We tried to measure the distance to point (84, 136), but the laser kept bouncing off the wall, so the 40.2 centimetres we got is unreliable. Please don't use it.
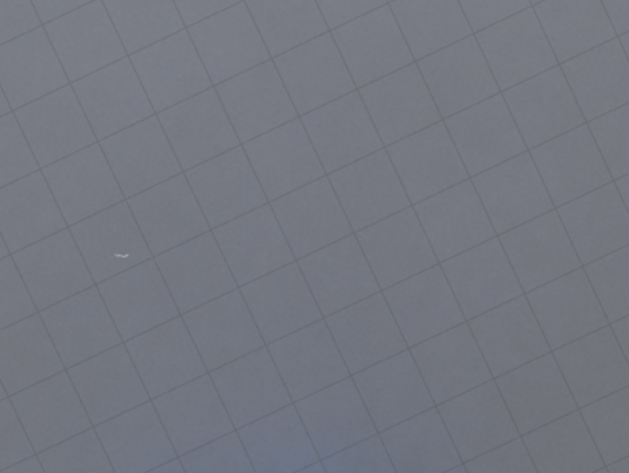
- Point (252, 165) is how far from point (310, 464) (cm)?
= 8.7
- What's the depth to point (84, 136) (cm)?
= 16.8
